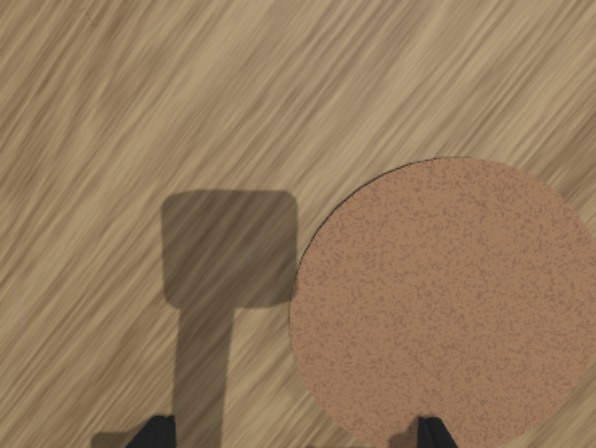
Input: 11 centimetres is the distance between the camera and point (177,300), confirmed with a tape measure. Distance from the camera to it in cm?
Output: That's 11 centimetres.
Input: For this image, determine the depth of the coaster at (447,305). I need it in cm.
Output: The depth is 10.5 centimetres.
